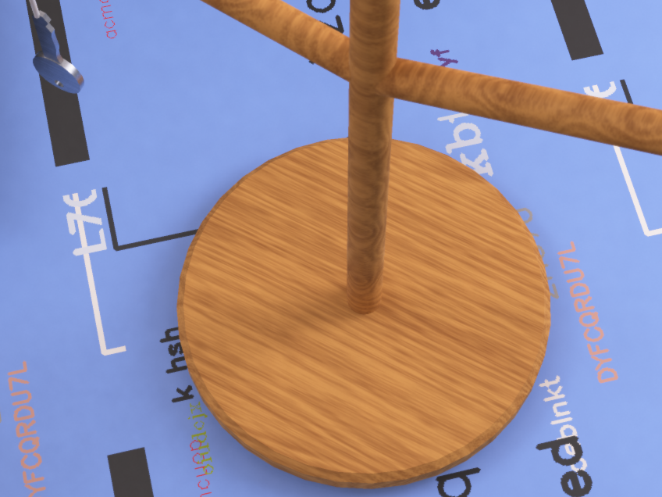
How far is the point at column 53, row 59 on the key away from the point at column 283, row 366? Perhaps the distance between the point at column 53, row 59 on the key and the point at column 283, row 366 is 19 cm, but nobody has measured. Approximately 15 cm
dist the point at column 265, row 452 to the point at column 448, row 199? Approximately 13.2 cm
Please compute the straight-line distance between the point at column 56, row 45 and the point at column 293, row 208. Approximately 12.8 cm
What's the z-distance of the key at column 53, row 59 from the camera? Approximately 57.8 cm
